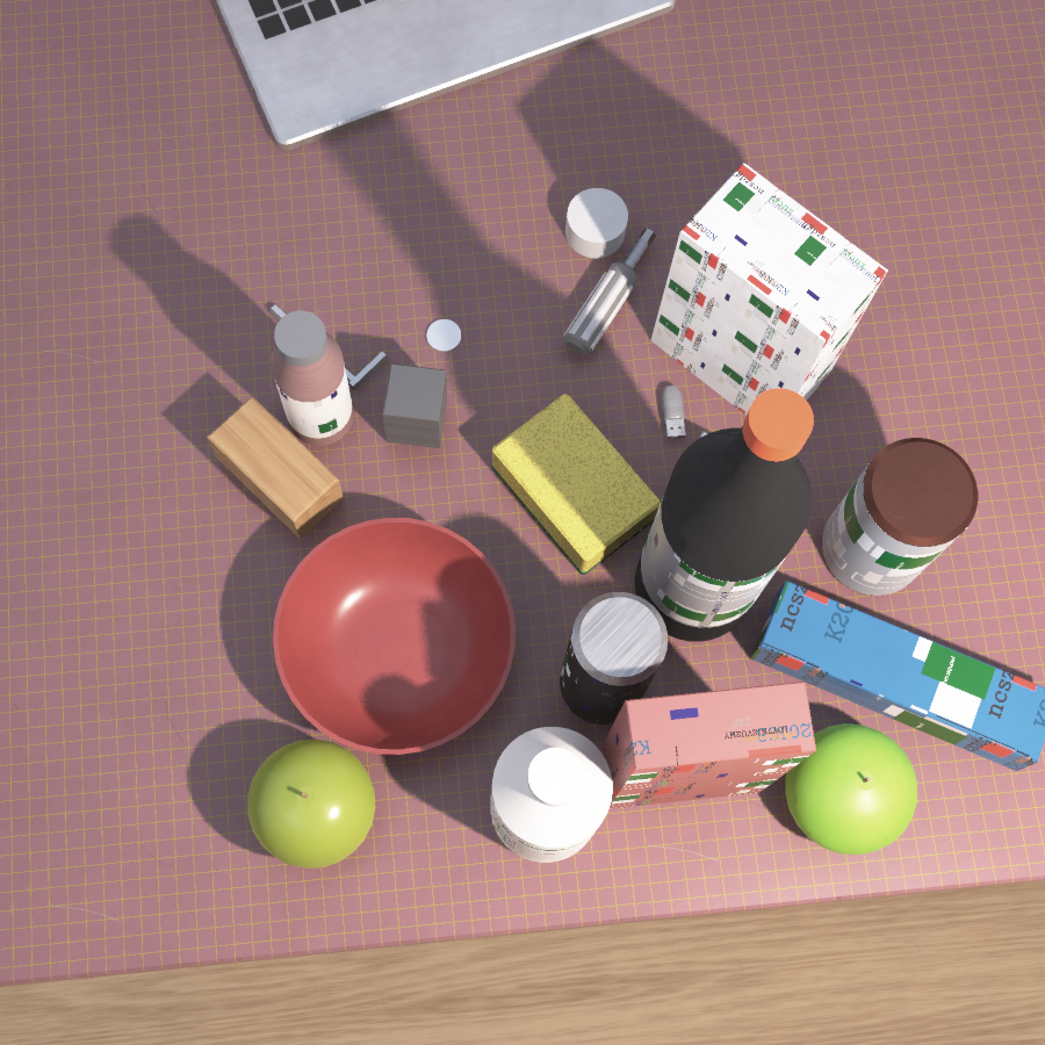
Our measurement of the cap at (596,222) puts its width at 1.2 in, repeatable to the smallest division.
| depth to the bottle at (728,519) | 23.9 in |
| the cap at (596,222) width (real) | 1.2 in |
